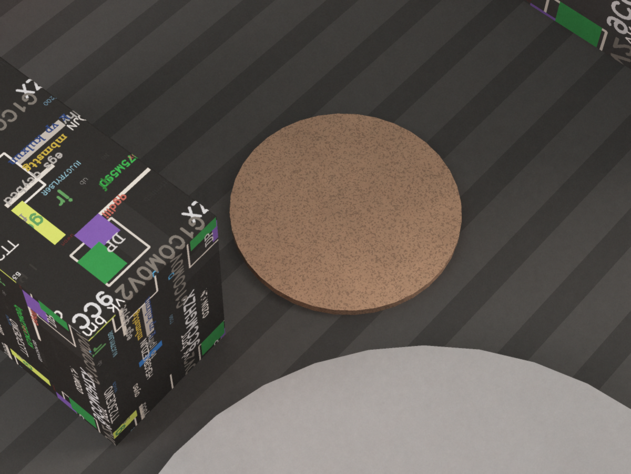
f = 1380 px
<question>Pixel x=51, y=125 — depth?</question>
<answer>52.4 cm.</answer>
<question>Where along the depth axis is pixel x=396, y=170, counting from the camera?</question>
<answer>62.7 cm.</answer>
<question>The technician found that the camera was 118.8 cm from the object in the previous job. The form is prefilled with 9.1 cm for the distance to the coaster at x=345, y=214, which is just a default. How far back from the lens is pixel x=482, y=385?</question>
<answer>55.9 cm.</answer>
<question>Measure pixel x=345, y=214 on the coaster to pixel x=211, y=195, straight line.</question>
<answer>6.1 cm.</answer>
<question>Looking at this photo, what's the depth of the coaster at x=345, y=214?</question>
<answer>61.5 cm.</answer>
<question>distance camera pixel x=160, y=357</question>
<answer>54.2 cm.</answer>
